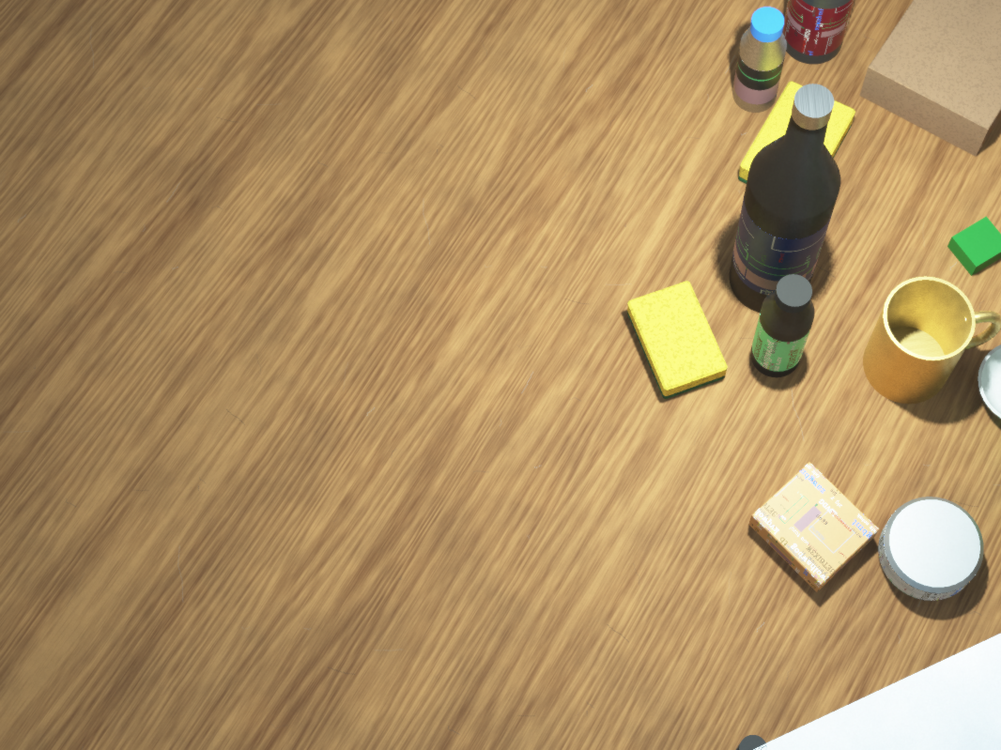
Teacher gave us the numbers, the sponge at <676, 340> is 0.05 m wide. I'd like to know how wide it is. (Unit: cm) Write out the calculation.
Actual span ≈ 5.0 cm (your figure)
No estimate is needed, so the answer is 5.0 cm.
